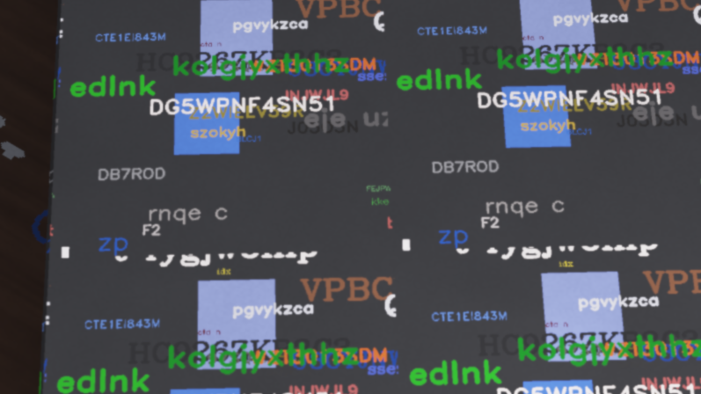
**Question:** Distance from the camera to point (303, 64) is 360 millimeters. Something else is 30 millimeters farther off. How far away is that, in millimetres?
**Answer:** It works out to 390 millimeters.

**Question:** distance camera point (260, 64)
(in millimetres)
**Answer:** The camera is 360 millimeters from point (260, 64).

